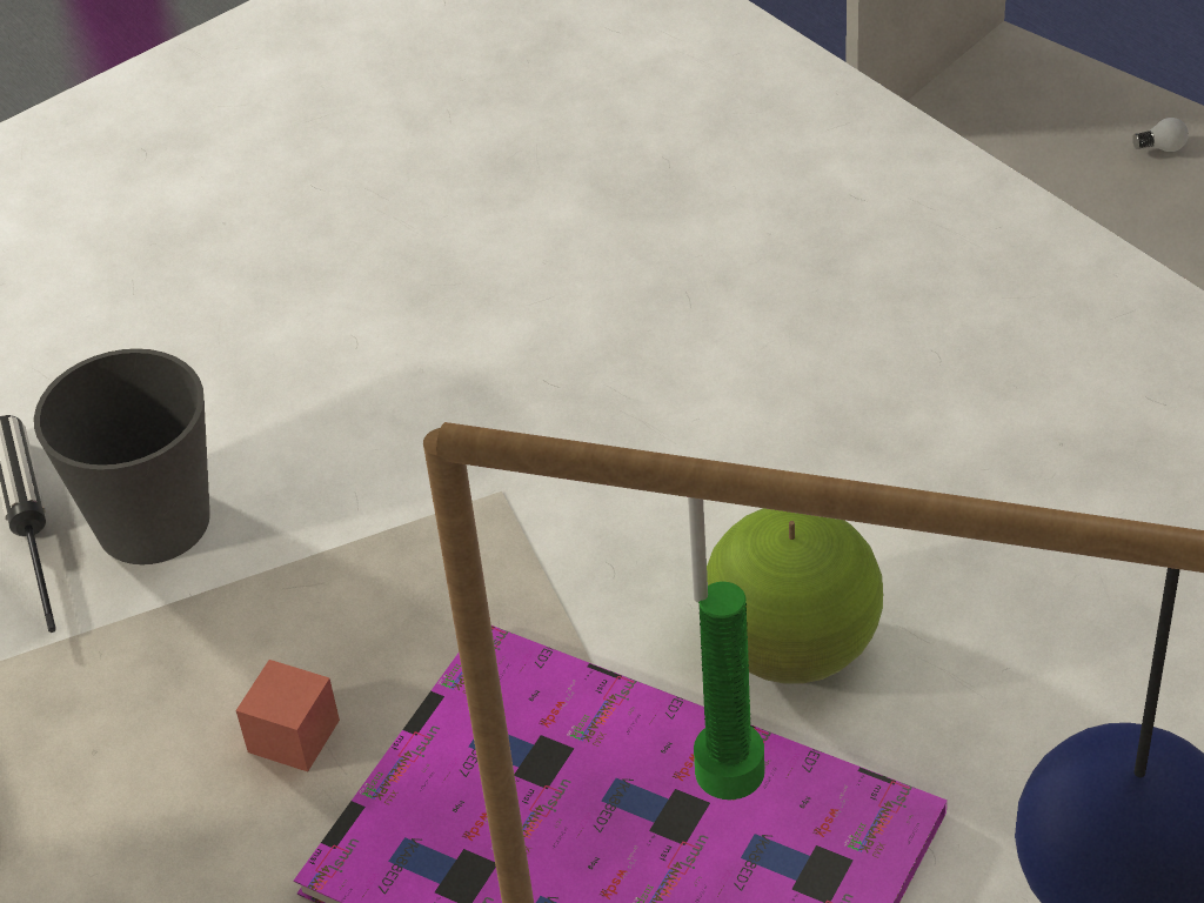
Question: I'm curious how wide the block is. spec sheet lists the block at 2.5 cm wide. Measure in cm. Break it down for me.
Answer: Physical size = 2.5 cm (your figure)
No estimate is needed, so the answer is 2.5 cm.
